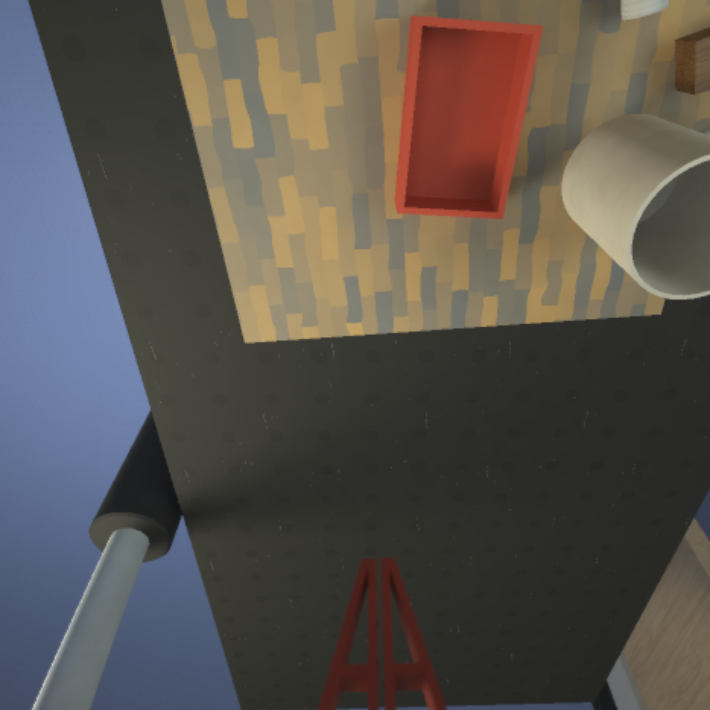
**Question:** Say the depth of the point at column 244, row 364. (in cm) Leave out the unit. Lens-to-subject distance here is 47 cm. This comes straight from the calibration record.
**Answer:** 47

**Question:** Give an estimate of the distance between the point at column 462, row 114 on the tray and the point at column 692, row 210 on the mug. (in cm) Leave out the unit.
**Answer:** 17.6

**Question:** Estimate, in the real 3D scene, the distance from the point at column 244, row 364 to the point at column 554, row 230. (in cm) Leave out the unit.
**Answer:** 29.1

